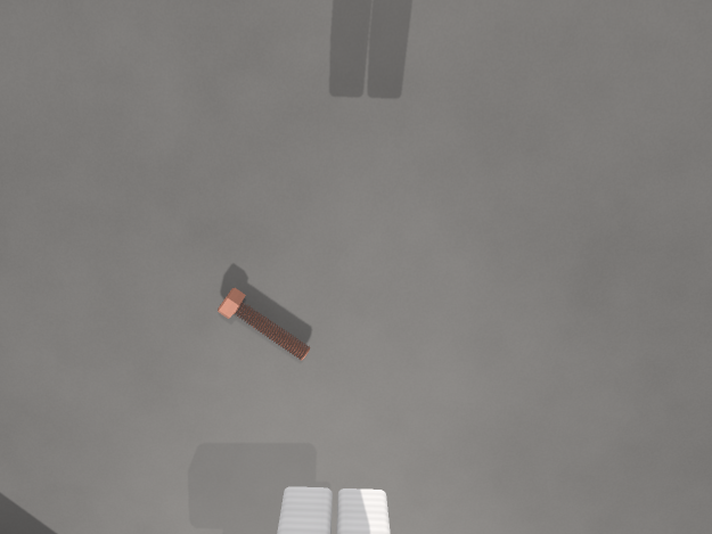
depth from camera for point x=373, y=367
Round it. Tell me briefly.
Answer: I'd estimate 0.21 m.
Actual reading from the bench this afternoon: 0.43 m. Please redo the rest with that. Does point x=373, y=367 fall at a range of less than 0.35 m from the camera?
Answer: no
